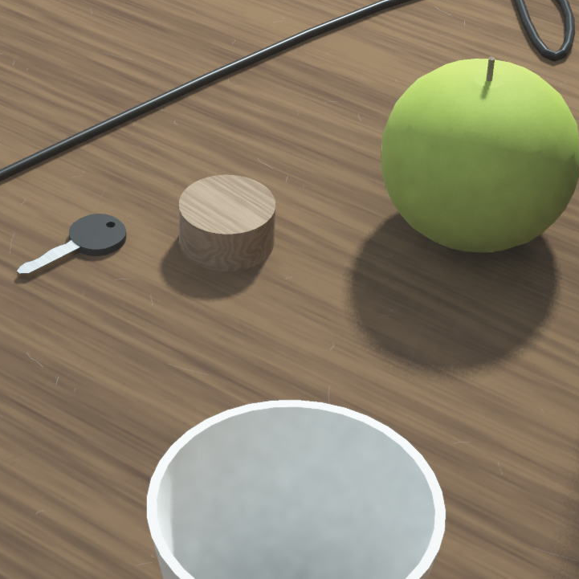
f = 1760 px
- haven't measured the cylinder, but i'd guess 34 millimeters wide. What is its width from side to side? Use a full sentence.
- The width of the cylinder is 40 millimeters.
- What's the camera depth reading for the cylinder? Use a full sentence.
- Relative to the camera, the cylinder sits at a depth of 732 millimeters.
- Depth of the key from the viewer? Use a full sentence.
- Seen from the camera, the key lies at a depth of 750 millimeters.
